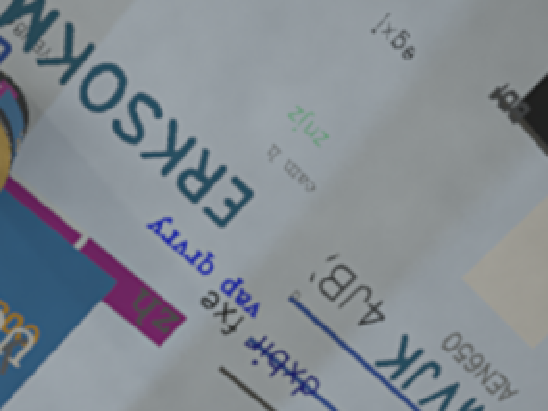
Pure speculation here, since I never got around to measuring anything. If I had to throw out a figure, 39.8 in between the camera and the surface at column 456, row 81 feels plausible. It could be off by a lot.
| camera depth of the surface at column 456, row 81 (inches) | 19.1 |
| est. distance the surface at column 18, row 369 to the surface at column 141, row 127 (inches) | 6.6 |
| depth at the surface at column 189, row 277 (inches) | 18.7 |
